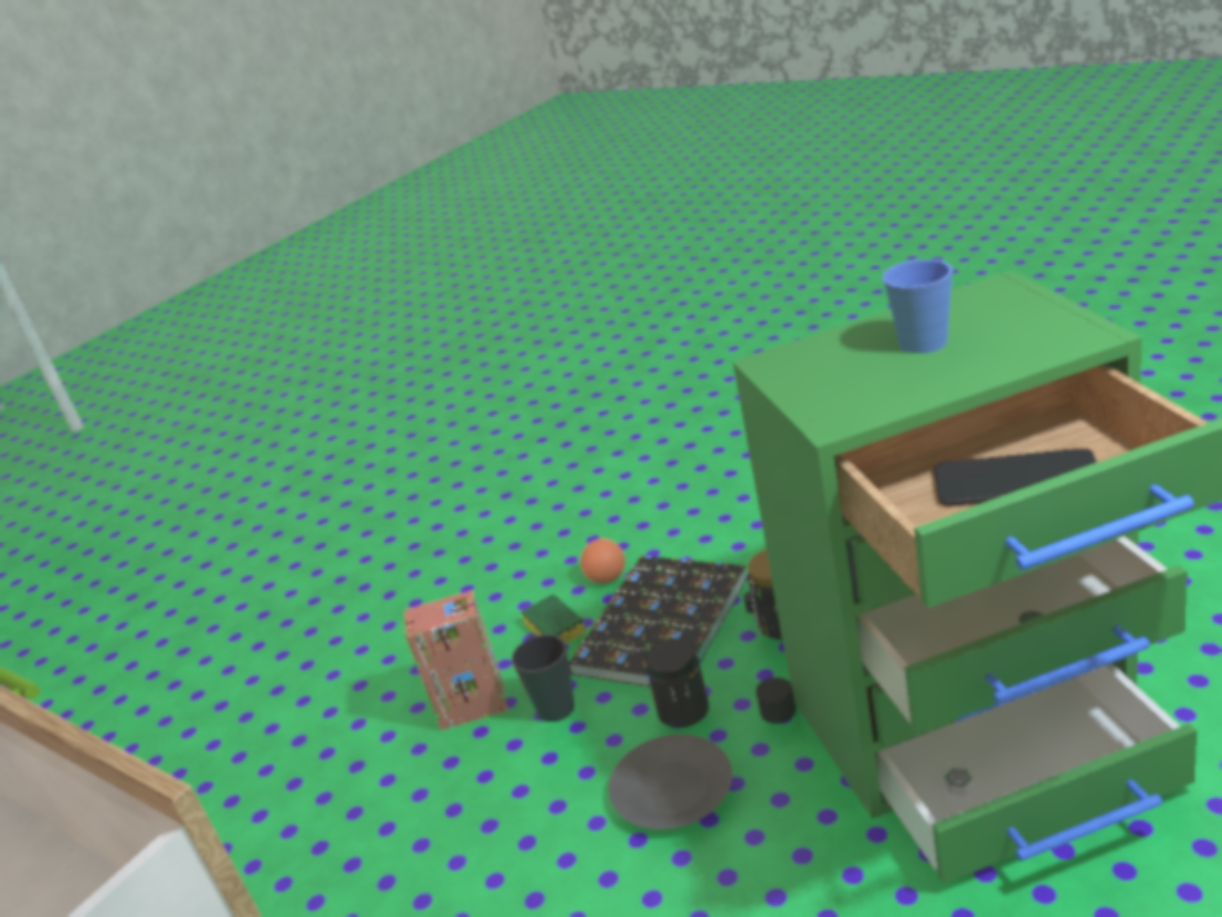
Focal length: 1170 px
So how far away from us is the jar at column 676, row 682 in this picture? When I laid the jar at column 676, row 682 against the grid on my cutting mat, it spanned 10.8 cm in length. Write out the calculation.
Actual span = 10.8 cm (from the question)
Edge pixels: (666, 641), (687, 726)
Span in pixels = sqrt((687 - 666)^2 + (726 - 641)^2) = 88 px
Distance = focal length * actual span / span in pixels = 1170 * 10.8 / 88 = 143.6 cm
